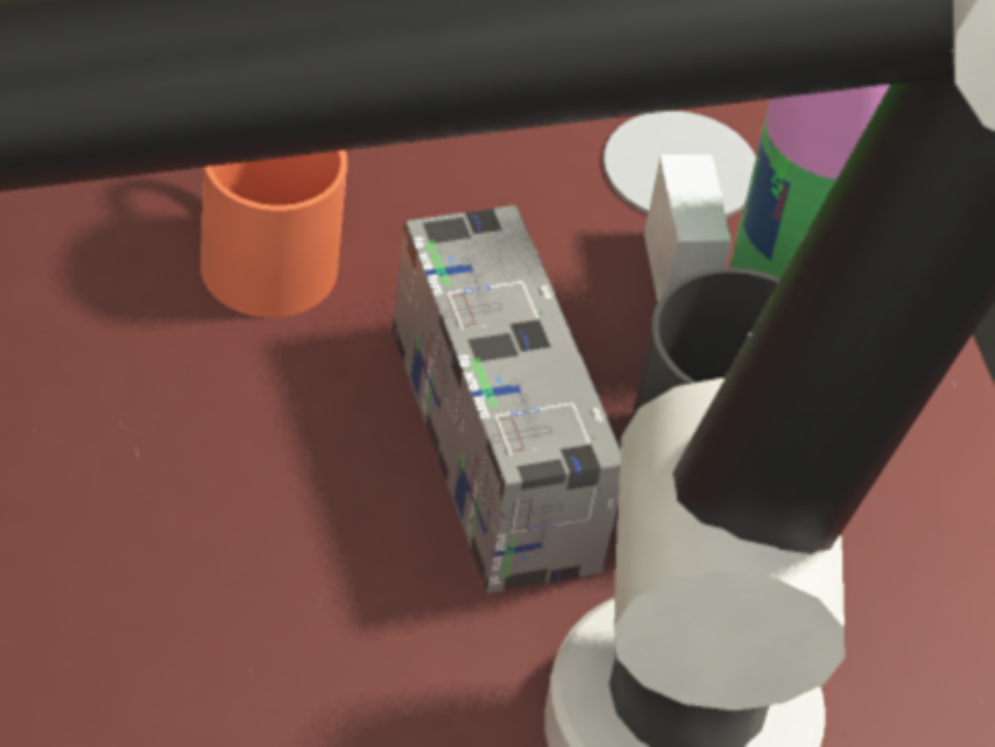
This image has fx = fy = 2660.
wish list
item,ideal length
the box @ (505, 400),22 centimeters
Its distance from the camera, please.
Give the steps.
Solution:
True size ≈ 20.1 cm
Opposite edges: (442, 215), (573, 577)
Size in pixels = √((573 − 442)² + (577 − 215)²) = 385 px
Depth = focal length × true size ÷ size in pixels = 2660 × 20.1 ÷ 385 = 138.9 cm
